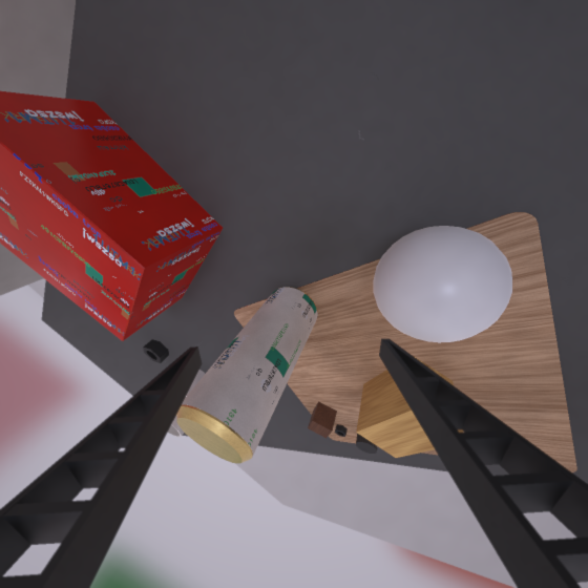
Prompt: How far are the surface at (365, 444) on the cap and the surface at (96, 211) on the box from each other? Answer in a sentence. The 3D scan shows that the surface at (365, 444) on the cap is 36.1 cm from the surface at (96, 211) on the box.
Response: Measured in 3D, the distance from the surface at (365, 444) on the cap to the surface at (96, 211) on the box is 36.1 cm.

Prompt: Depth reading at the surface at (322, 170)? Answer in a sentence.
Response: Relative to the camera, the surface at (322, 170) sits at a depth of 14.9 cm.

